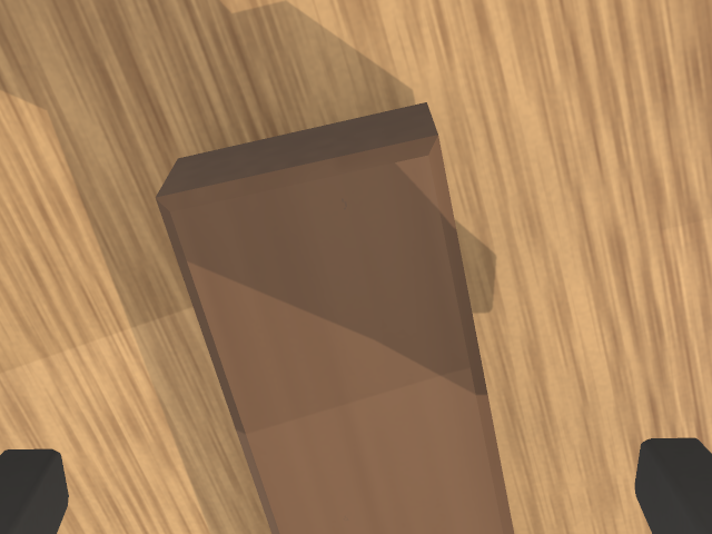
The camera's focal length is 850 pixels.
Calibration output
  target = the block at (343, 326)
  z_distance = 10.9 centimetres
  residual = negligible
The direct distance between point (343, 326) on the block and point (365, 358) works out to 0.6 centimetres.
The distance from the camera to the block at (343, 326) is 10.9 centimetres.
